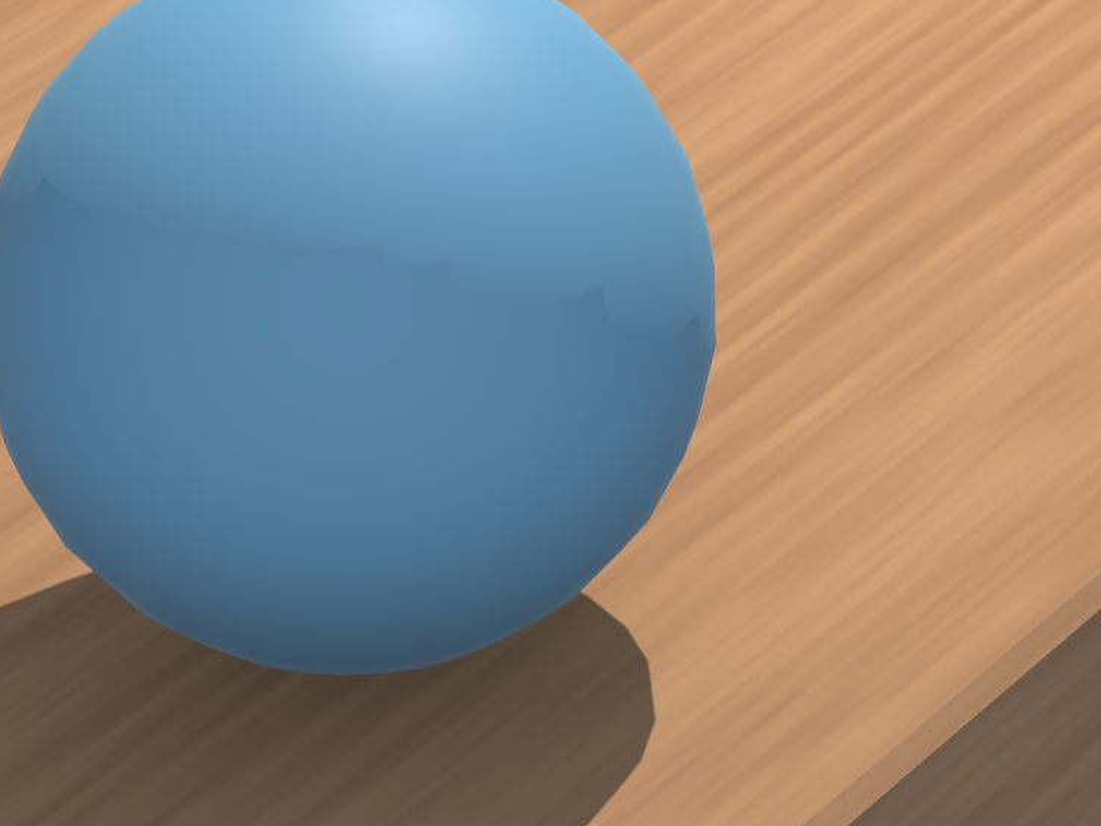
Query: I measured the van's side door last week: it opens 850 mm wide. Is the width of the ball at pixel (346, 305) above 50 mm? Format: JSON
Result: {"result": true}
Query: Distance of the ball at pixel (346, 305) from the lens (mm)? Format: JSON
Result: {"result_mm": 791}
